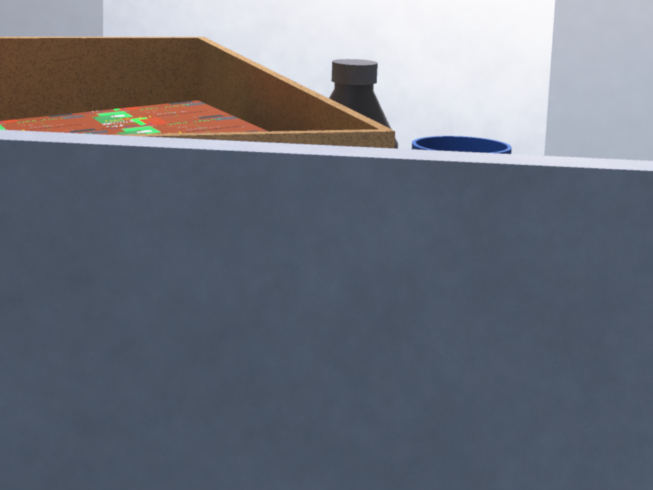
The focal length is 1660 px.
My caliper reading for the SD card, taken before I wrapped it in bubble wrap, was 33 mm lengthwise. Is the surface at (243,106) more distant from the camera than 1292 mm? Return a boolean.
false
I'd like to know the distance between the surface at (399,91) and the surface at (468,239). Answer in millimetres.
2007 mm
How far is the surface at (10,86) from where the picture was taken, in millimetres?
1179 mm
